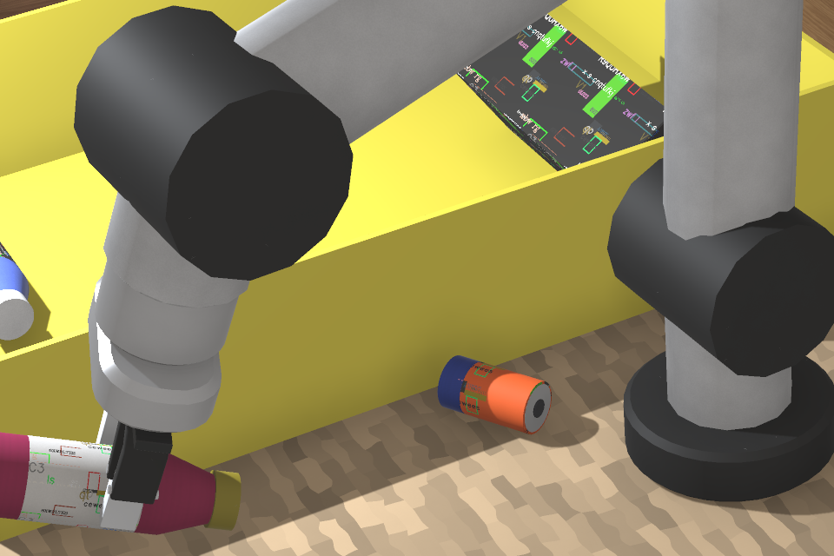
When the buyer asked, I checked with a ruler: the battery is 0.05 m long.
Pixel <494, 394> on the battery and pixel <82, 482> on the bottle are 0.24 m apart.
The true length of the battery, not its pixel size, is 0.05 m.
